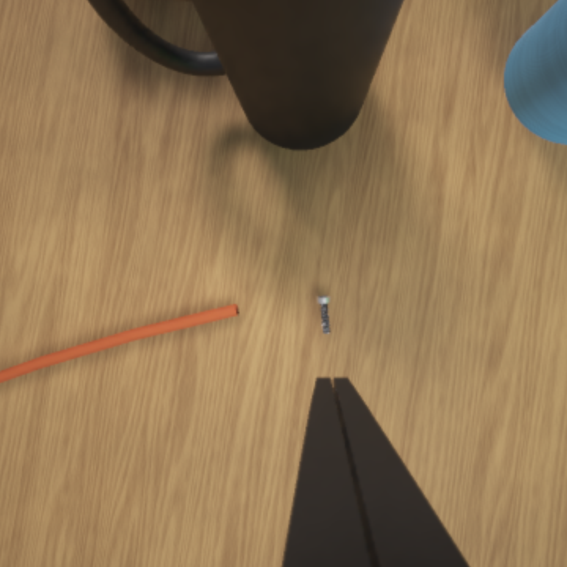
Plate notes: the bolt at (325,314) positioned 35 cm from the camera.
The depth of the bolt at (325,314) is 35 cm.
